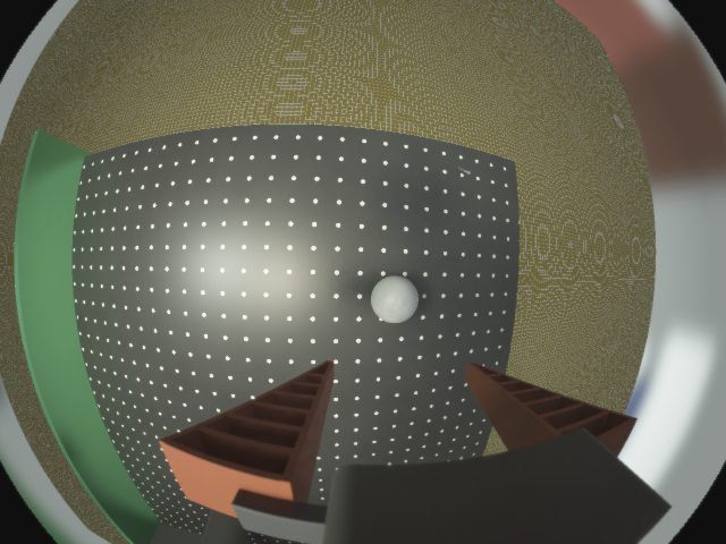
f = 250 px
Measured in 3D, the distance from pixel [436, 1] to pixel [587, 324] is 2971 mm.
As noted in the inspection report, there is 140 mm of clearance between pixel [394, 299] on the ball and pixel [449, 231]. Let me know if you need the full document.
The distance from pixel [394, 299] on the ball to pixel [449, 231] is 140 mm.
